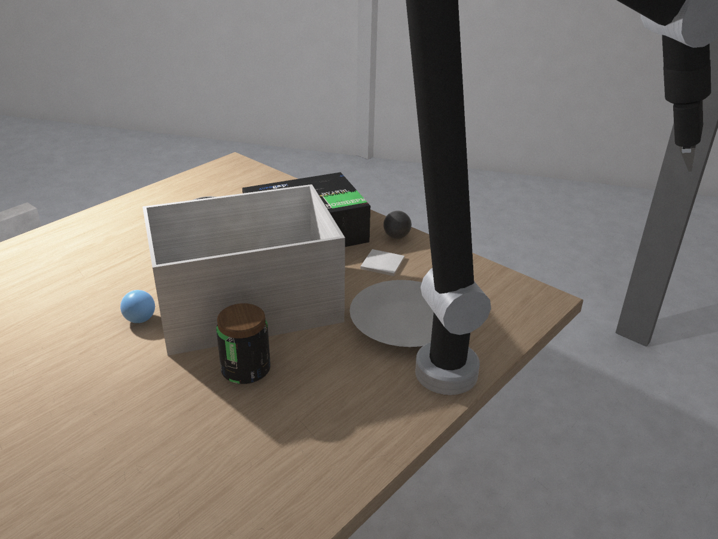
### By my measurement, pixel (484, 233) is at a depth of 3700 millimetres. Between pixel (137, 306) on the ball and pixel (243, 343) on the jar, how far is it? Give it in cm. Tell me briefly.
Straight line: 29.4 cm.

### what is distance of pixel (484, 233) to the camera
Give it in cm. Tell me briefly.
370 cm from the camera.

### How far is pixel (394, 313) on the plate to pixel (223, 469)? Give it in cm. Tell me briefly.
I get 50.6 cm.

